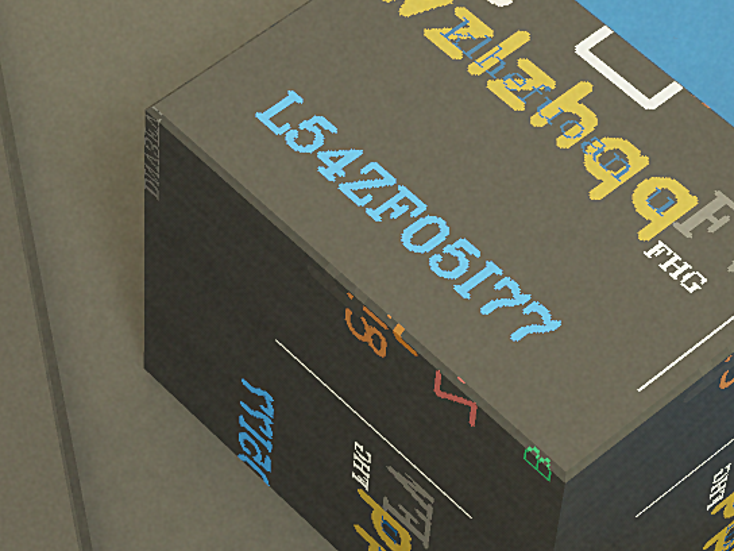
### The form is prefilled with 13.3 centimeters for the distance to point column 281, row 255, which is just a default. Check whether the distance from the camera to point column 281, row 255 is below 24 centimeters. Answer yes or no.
no

